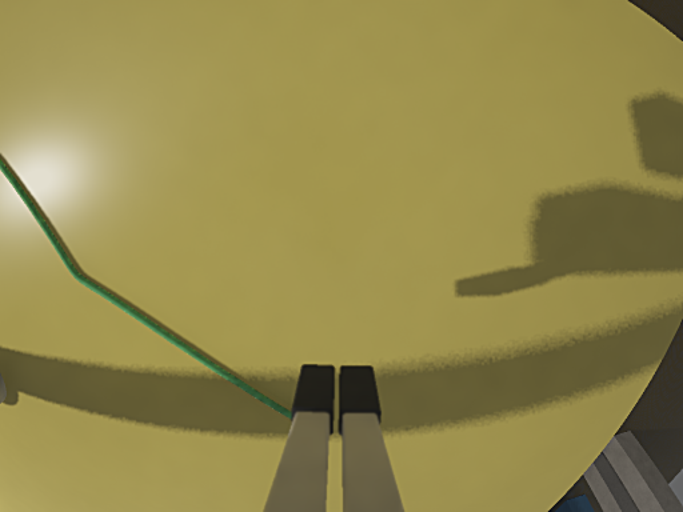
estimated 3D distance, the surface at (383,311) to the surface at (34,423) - 29 cm.
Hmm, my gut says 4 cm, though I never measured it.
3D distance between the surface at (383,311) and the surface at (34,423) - 29 cm.
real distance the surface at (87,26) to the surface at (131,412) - 20 cm.
